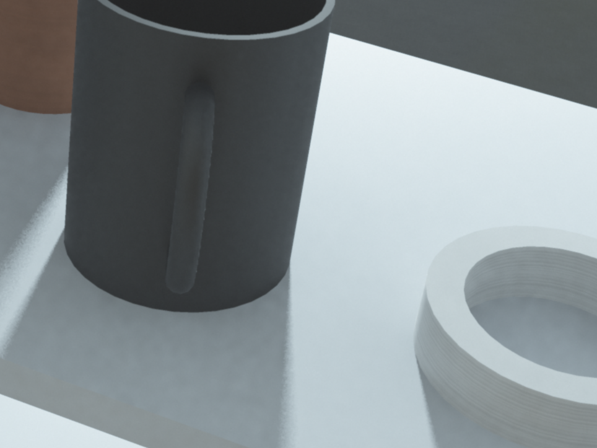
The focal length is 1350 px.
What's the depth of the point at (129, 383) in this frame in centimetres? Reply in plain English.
Looks like 45.2 centimeters.

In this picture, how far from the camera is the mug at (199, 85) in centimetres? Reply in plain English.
It's about 43.1 centimeters away.

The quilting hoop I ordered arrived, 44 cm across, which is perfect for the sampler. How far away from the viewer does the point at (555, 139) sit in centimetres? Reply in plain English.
Estimated at 63.8 centimeters.

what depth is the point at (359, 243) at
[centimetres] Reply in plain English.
Approximately 54.1 centimeters.

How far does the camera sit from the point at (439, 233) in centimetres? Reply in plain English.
55.6 centimeters from the camera.

